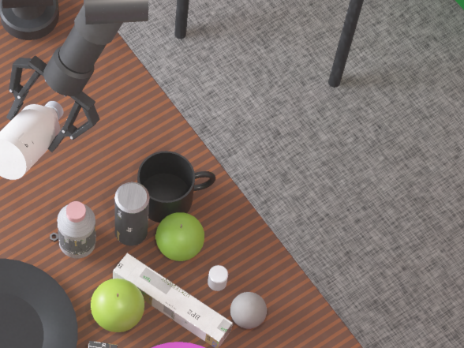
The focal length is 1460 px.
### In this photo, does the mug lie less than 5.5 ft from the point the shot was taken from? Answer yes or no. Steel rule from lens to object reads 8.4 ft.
No.

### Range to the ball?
Roughly 7.9 ft.

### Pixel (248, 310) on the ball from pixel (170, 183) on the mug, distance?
Roughly 1 ft.

